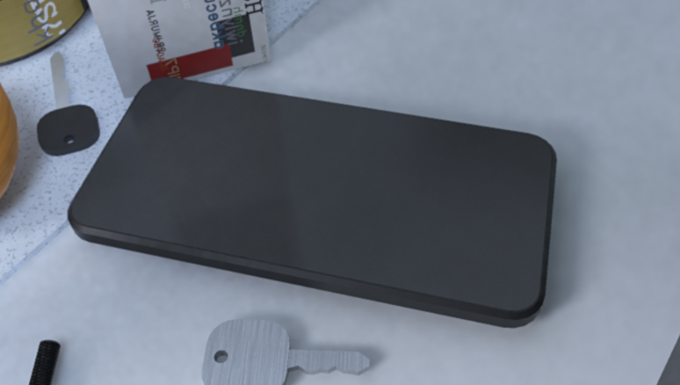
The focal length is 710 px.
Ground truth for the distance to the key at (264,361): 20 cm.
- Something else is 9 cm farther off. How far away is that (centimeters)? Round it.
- 29 cm
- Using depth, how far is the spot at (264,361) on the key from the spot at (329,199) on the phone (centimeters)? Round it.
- 6 cm
